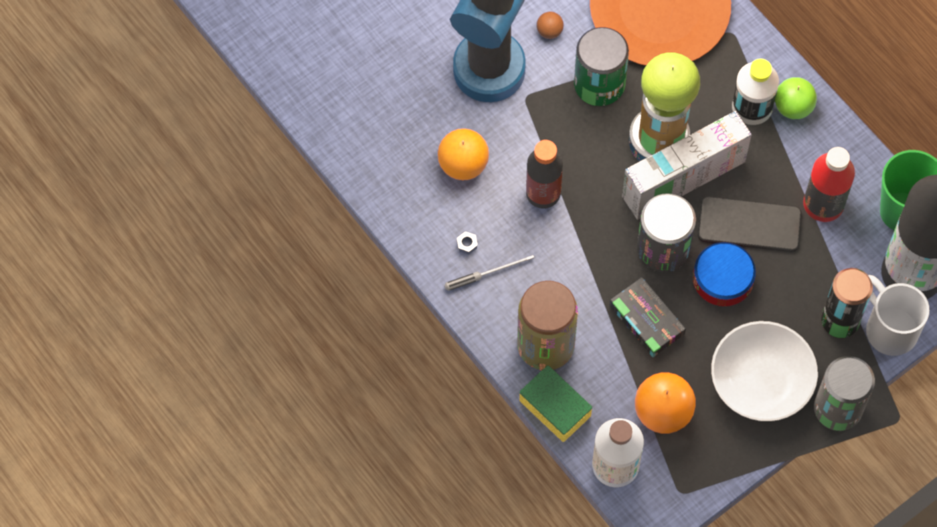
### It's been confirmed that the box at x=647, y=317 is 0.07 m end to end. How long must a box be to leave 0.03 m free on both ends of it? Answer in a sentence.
Going by the figure you gave, it's 0.13 m.

